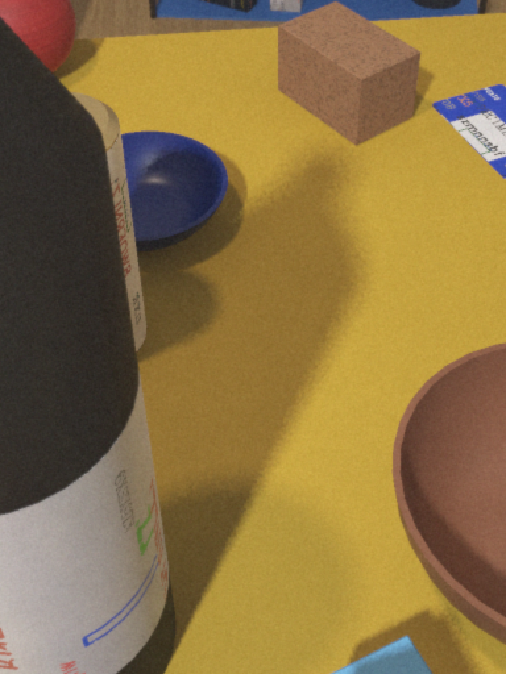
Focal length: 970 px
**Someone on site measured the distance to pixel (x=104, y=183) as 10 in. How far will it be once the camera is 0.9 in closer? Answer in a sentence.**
It works out to 9.1 in.

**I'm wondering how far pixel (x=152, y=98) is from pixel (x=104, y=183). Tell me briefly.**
20.1 in

